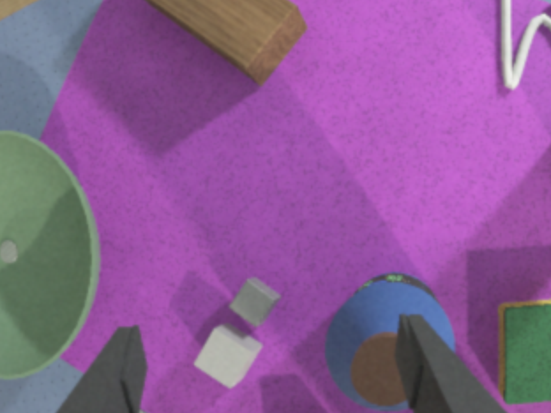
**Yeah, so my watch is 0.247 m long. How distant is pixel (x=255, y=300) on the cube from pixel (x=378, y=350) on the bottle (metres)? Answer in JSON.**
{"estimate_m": 0.172}

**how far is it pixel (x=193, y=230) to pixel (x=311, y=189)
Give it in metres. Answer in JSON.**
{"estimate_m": 0.094}

